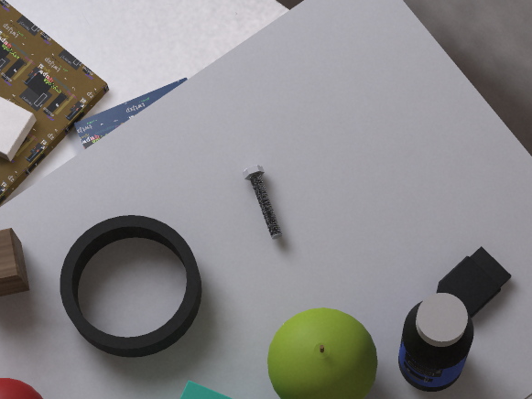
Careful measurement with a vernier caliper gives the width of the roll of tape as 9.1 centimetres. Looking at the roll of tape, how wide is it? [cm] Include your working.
True span ≈ 9.1 cm (your figure)
Answer: 9.1 cm
